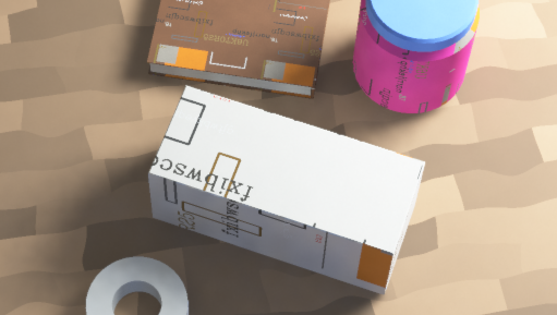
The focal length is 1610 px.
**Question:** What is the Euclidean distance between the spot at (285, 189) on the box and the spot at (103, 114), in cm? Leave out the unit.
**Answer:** 16.7

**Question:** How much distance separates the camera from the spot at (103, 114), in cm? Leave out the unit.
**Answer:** 110.9

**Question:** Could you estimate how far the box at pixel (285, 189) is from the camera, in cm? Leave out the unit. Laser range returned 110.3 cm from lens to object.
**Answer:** 110.3

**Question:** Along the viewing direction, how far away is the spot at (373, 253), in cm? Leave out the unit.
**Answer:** 109.4

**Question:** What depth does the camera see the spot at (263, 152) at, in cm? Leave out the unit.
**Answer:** 111.5

